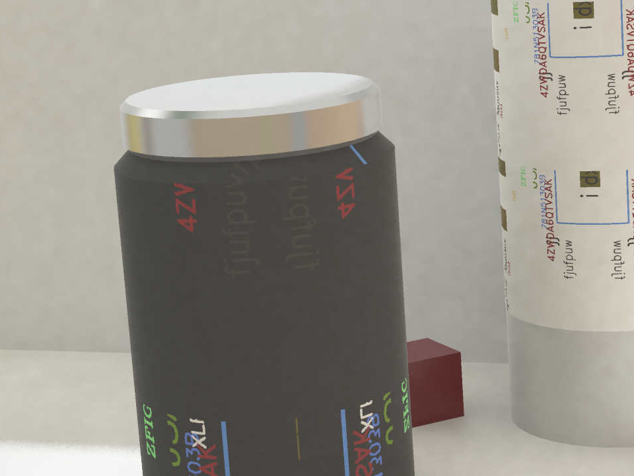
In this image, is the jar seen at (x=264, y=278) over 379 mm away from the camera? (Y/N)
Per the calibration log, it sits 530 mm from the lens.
Y
